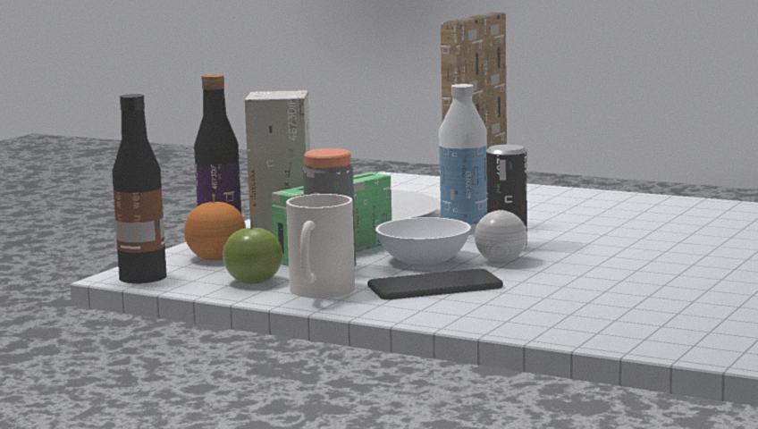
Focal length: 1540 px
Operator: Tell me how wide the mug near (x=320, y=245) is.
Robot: About 0.08 m.
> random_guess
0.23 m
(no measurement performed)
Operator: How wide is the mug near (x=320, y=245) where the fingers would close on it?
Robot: It's about 0.08 m across.
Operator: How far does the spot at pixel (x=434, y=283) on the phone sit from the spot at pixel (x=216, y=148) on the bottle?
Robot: It comes to 0.39 m.
